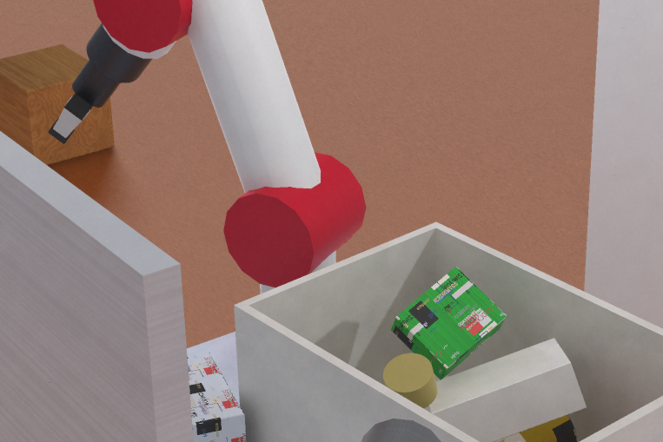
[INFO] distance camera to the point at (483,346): 1.67 metres
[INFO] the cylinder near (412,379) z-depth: 1.48 metres
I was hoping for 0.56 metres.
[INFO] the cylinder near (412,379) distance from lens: 1.48 metres
